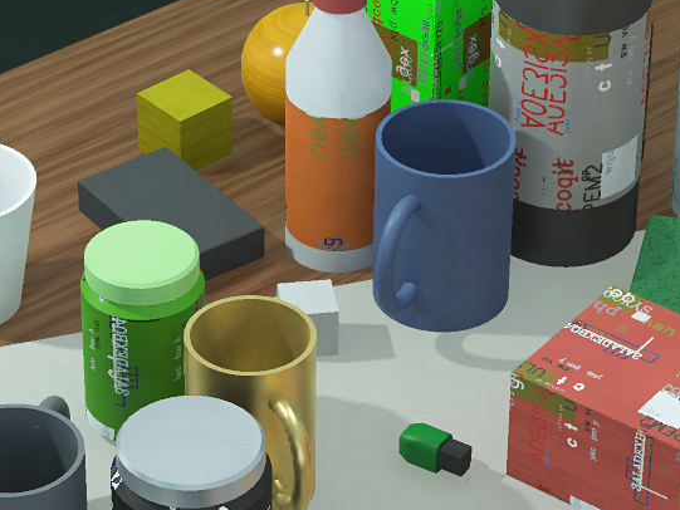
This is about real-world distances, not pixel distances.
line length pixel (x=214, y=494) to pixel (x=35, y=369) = 0.26 m
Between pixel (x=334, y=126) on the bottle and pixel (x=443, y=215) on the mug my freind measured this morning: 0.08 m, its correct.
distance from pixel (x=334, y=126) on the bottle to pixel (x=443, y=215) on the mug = 0.08 m
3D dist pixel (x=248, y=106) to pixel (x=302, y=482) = 0.41 m
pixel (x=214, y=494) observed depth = 1.55 m
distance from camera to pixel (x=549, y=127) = 1.79 m
